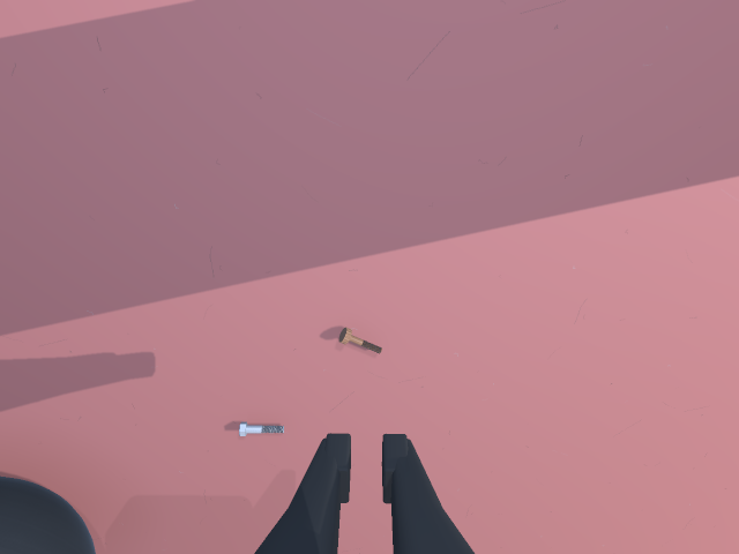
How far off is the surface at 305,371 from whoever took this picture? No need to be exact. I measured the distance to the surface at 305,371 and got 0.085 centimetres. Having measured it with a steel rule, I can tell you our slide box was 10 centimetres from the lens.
0.085 centimetres can't be right. It looks like about 22 centimetres.
